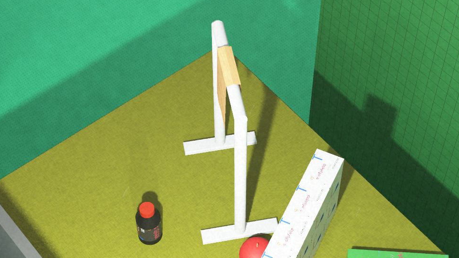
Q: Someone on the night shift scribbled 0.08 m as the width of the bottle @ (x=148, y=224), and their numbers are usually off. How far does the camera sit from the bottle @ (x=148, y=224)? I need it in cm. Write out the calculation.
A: Real size ≈ 4.9 cm
Edge pixels: (136, 225), (160, 221)
Size in pixels = √((160 - 136)² + (225 - 221)²) = 24 px
Focal length ≈ 980 px
Depth = focal length · real size / size in pixels = 980 · 4.9 / 24 = 200.1 cm
